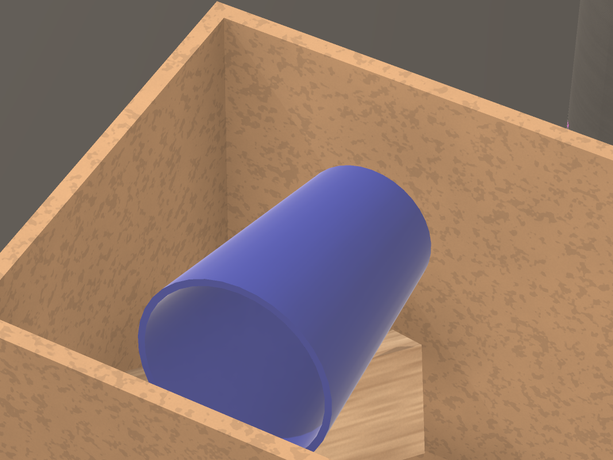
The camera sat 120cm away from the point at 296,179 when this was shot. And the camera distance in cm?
120
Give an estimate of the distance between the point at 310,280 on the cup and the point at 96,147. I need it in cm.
11.4
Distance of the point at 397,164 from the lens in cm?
116.1
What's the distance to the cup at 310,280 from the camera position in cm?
104.6
